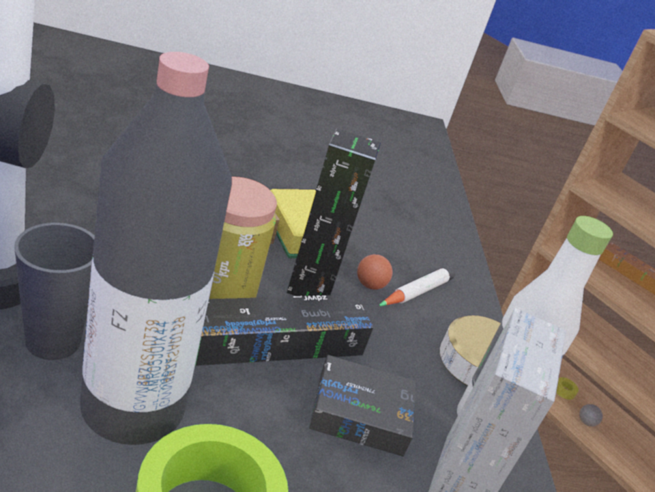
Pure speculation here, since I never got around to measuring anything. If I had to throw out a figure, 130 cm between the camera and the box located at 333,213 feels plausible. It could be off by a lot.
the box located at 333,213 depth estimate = 73 cm.
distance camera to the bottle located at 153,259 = 48 cm.
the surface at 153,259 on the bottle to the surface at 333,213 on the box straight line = 28 cm.
